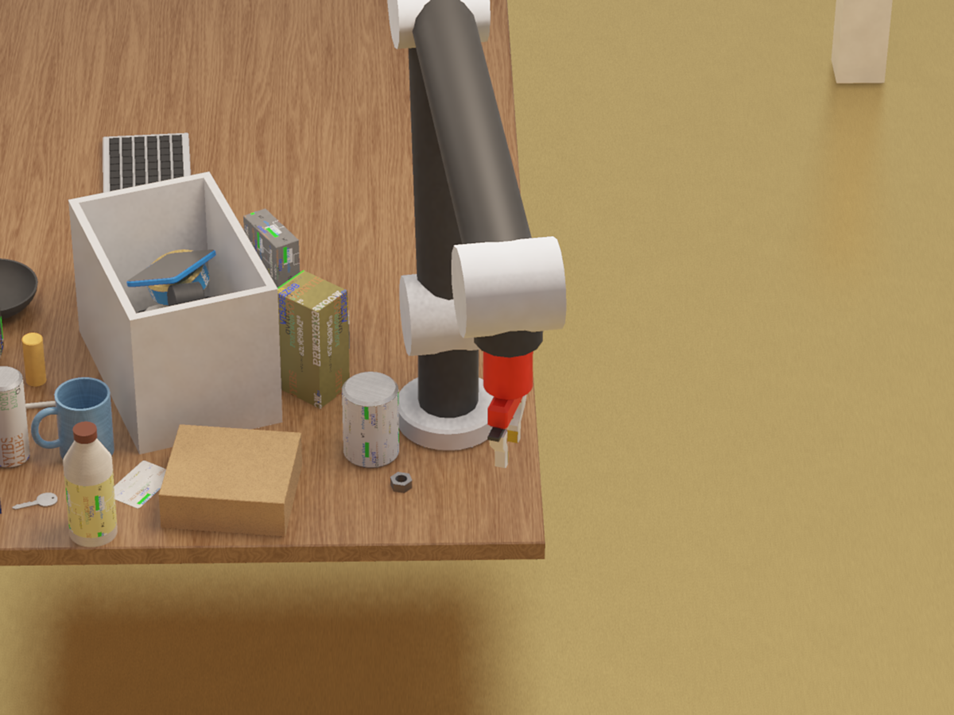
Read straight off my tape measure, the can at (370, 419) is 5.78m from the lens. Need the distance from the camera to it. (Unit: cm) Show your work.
Depth ≈ 578.0 cm (from the question)
Answer: 578.0 cm
